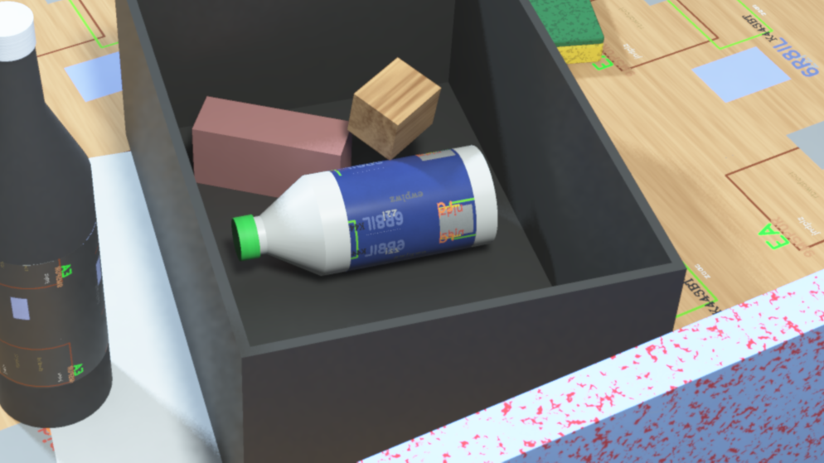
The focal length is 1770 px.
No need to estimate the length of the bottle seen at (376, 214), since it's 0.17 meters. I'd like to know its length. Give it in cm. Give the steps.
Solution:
Real size = 17.0 cm (given)
There's nothing to calculate: the length is 17.0 cm.
